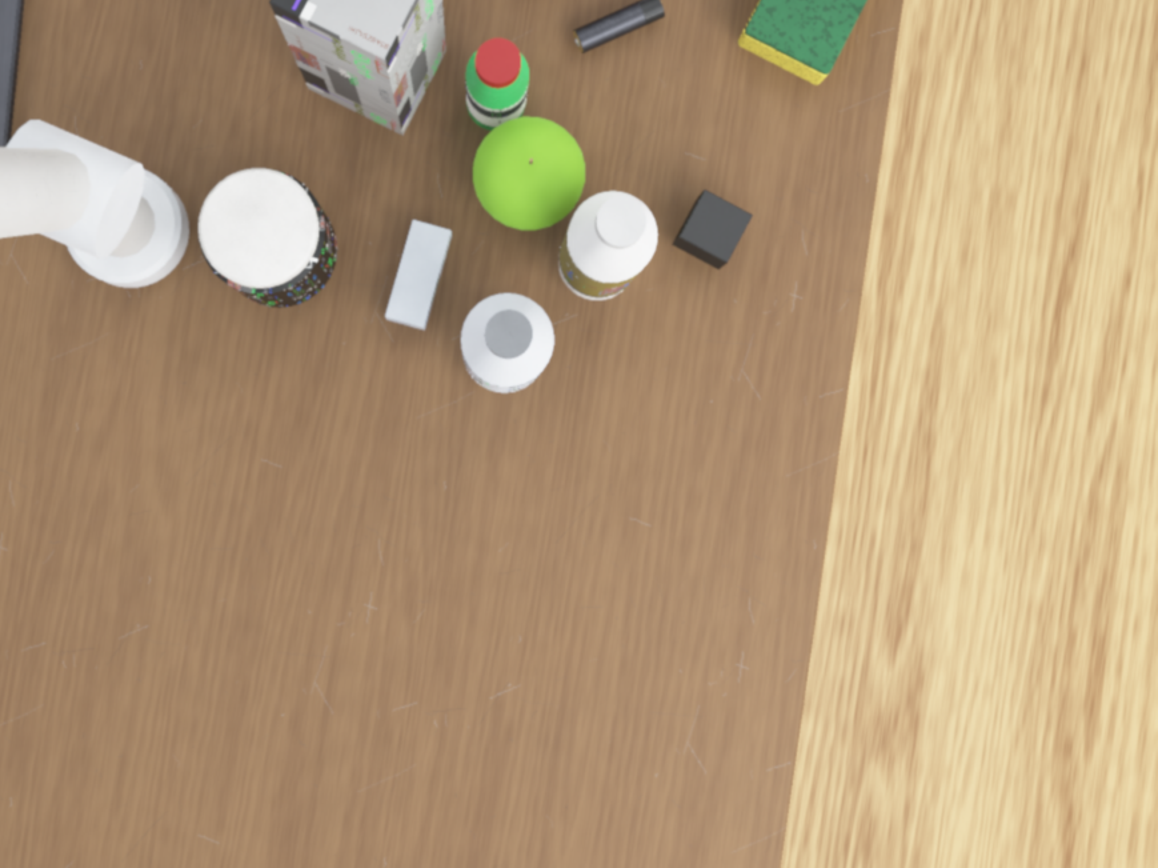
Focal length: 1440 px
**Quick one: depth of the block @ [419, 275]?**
Around 101.5 cm

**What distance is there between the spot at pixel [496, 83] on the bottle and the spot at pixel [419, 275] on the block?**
Around 15.3 cm

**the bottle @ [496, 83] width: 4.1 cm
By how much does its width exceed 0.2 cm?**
3.9 cm

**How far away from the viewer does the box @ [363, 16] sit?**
Around 85.1 cm

